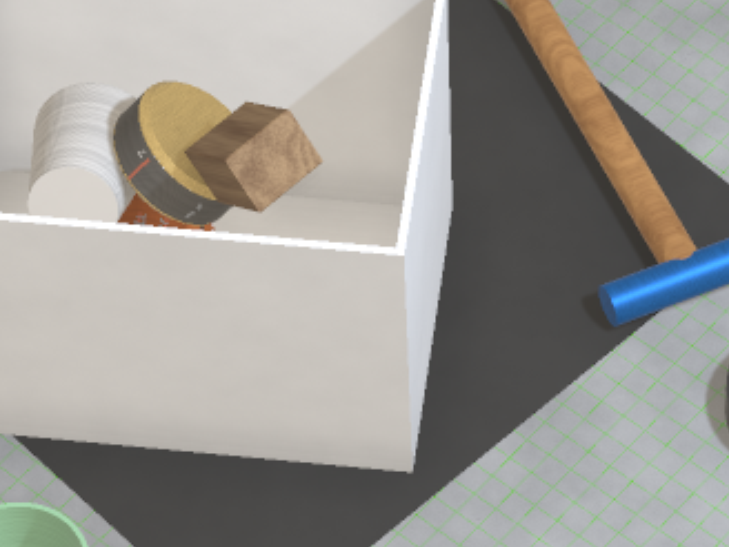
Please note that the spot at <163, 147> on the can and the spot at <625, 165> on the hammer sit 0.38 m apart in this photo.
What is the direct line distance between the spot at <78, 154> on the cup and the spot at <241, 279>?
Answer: 0.17 m.
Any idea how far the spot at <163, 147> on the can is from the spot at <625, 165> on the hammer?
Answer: 0.38 m.
